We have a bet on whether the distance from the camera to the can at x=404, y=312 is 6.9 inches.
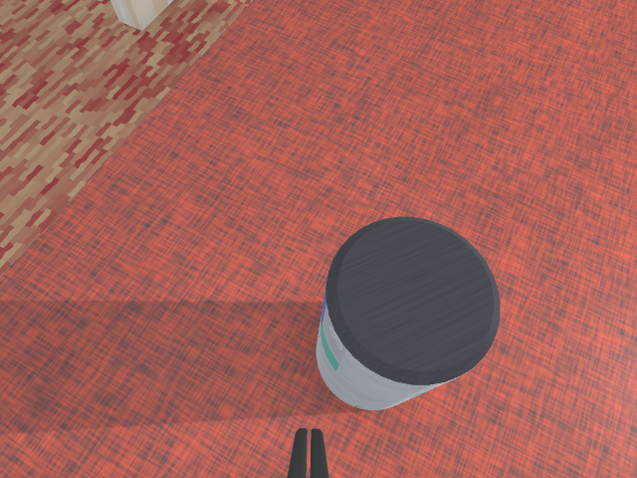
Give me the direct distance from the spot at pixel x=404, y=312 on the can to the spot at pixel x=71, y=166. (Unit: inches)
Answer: I'd say 52.1 inches.
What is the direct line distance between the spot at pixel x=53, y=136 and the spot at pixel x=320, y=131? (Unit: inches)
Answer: I'd say 48.5 inches.
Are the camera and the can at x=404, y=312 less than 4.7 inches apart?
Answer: no
